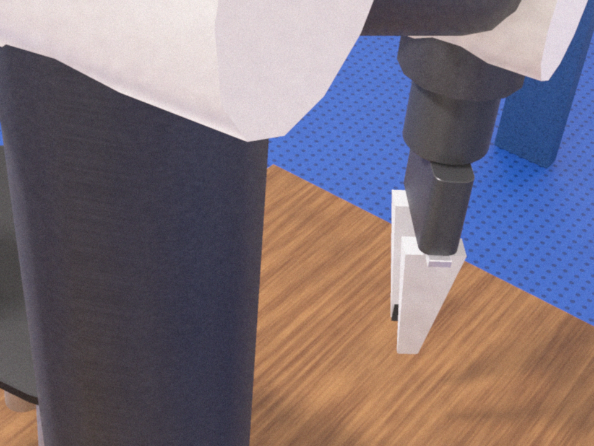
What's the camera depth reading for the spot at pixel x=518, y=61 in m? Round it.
0.65m.
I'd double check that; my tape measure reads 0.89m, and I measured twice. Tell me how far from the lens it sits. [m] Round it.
0.89m.
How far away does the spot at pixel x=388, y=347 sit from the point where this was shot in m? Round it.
1.34m.
